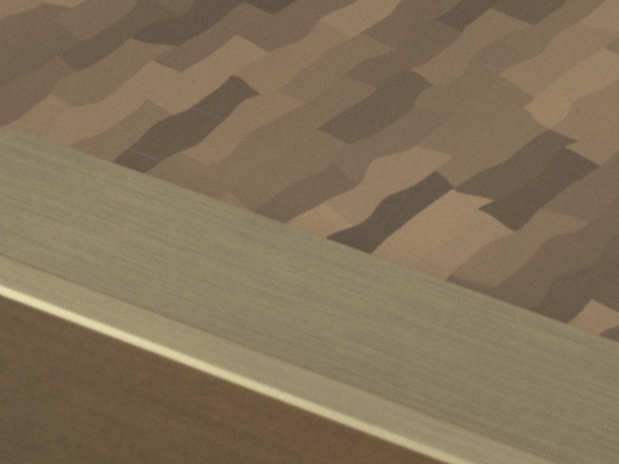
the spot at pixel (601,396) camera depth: 106.1 centimeters
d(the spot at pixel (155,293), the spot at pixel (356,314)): 5.2 centimeters
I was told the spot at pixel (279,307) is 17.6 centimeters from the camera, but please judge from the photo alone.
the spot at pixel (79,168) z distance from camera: 114.4 centimeters
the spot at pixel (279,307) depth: 109.3 centimeters
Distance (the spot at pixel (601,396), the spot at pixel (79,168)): 16.7 centimeters
